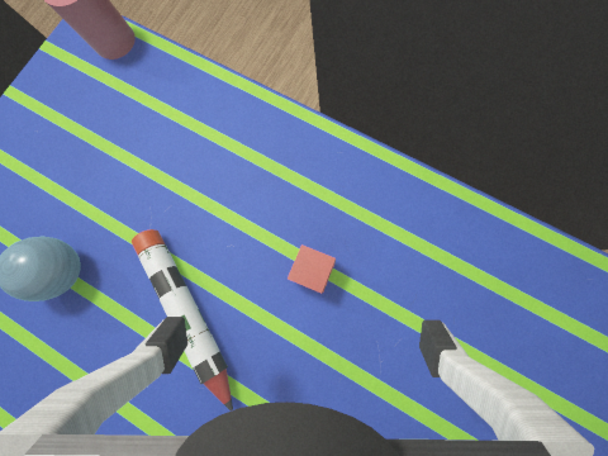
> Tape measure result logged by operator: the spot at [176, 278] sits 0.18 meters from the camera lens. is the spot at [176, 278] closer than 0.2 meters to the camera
yes
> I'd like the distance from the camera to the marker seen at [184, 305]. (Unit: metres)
The camera is 0.17 meters from the marker seen at [184, 305].
